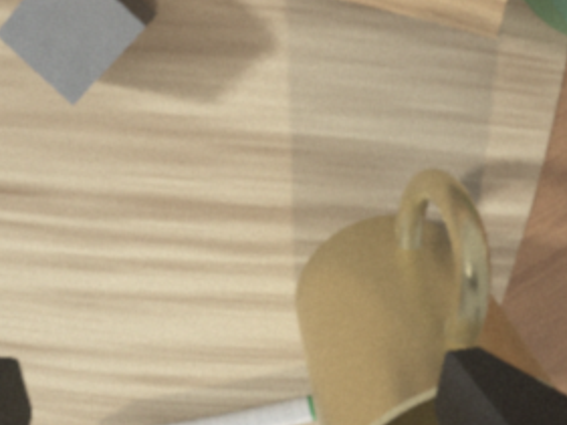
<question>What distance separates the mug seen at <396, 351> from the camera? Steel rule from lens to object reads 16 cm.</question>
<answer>16 cm</answer>
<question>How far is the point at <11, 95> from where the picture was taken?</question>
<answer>19.3 cm</answer>
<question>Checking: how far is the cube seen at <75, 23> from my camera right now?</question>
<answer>15.4 cm</answer>
